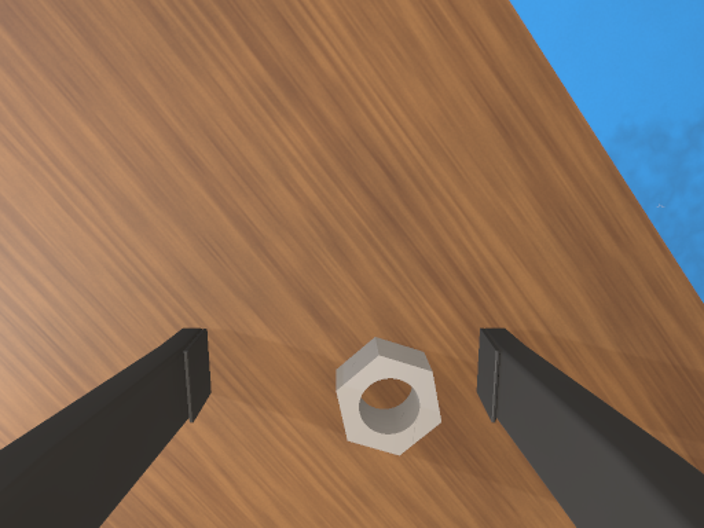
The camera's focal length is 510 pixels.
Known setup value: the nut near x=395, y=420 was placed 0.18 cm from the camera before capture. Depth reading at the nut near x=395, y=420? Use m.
That 0.18 cm doesn't fit this picture. I'd estimate 0.178 meters.

